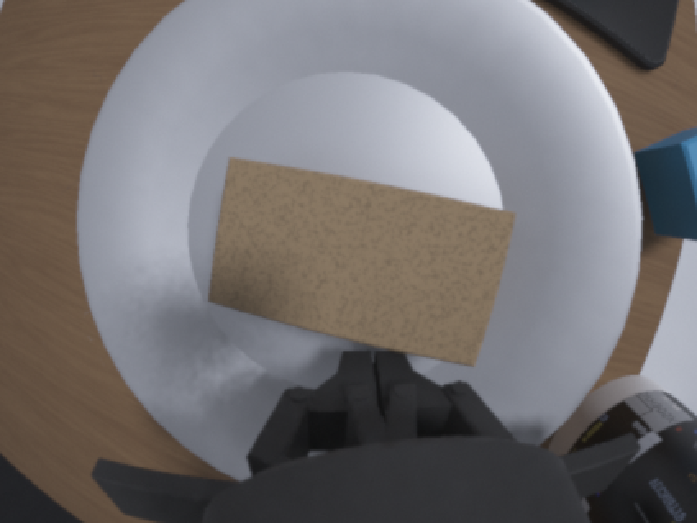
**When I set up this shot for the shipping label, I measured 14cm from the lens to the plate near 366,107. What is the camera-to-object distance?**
14cm

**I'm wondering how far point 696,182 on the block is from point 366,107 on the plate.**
13.3cm

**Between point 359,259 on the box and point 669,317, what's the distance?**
16.1cm

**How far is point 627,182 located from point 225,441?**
19.8cm

